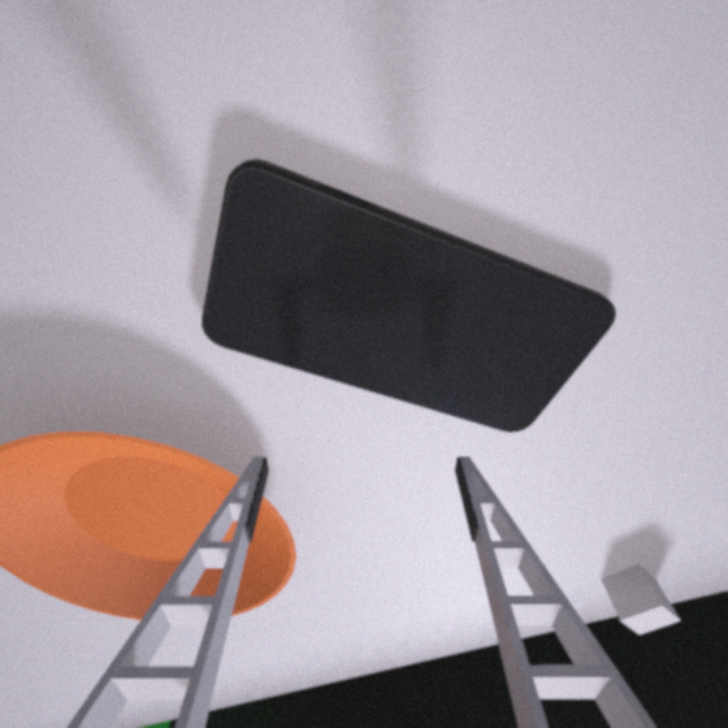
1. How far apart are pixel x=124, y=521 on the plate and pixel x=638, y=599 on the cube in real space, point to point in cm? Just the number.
30.3
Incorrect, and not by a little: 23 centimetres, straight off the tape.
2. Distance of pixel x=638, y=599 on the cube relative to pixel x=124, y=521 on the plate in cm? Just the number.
23
